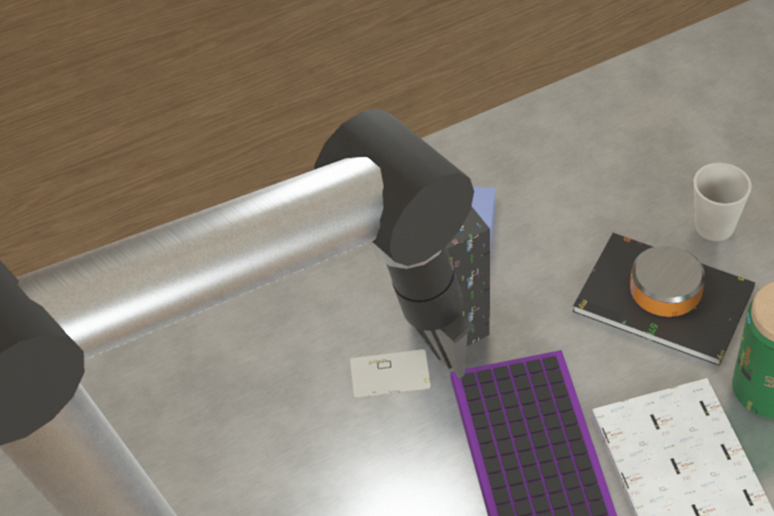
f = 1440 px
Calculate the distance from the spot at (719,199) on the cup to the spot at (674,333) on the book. around 0.21 m
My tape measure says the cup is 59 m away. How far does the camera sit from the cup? It looks closer to 1.77 m, so I'd double-check that 59 m.
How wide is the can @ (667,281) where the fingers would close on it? around 0.08 m
